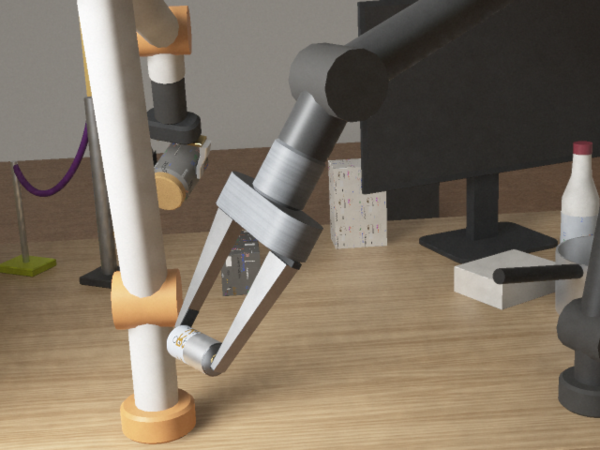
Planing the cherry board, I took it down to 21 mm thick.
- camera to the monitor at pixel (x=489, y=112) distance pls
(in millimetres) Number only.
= 1748
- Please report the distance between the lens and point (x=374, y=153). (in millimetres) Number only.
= 1666
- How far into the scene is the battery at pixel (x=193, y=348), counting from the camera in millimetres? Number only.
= 902
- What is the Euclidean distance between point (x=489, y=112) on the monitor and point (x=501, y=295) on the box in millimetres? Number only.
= 402
